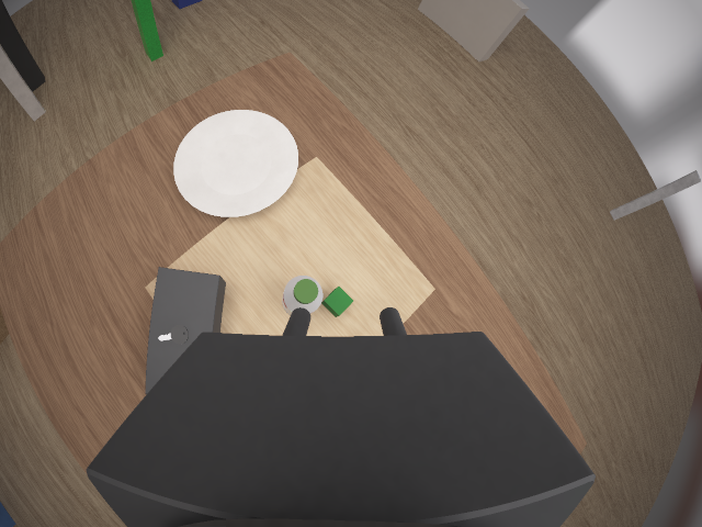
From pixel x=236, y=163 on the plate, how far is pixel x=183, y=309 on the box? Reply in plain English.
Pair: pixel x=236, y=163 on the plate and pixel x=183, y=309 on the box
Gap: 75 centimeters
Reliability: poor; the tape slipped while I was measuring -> I get 27.4 centimeters.
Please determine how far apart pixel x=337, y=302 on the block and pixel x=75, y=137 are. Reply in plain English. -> Just about 178.4 centimeters.
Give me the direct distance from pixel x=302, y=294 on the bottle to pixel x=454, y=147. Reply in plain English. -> Somewhere around 162.1 centimeters.
